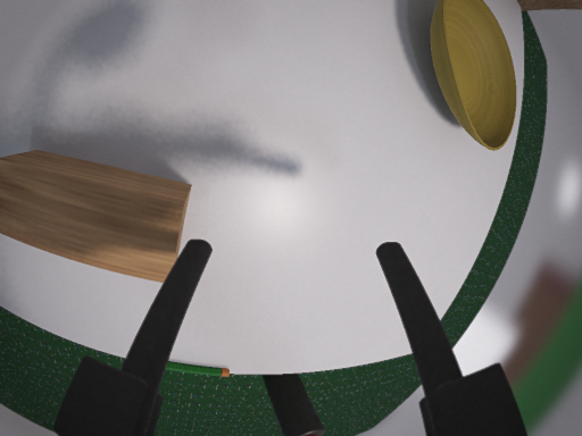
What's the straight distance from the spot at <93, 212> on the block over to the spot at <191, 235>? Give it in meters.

Approx. 0.072 metres.

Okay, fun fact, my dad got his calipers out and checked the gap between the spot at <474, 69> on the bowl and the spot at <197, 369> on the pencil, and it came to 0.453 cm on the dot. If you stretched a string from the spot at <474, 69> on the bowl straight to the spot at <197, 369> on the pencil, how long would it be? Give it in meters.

About 0.453 metres, going by the photo. Is 0.453 cm a typo?

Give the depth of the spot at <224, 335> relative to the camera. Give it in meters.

Approx. 0.186 metres.

